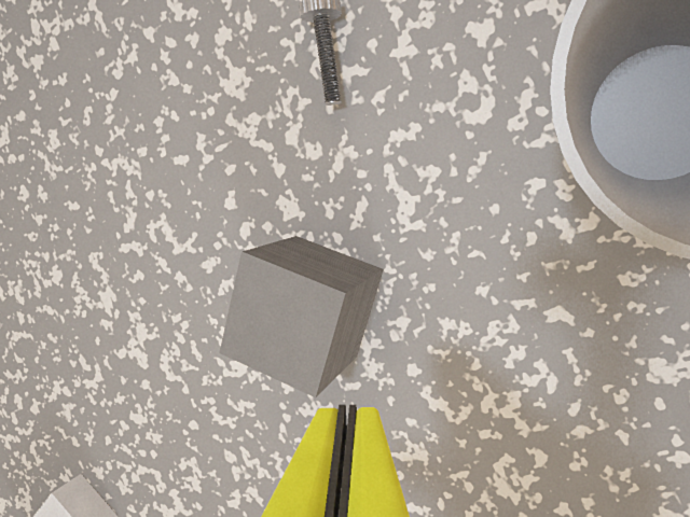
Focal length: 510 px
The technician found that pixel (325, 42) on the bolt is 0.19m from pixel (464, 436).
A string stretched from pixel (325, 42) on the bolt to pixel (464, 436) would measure 0.19m.
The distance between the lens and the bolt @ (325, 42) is 0.219m.
